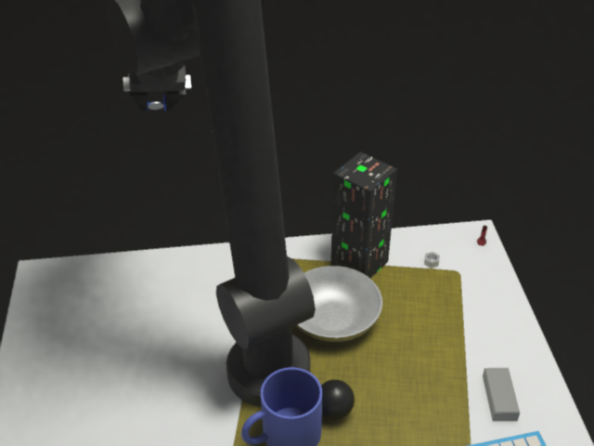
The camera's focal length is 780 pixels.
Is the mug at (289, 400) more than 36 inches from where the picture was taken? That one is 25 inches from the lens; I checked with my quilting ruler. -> no
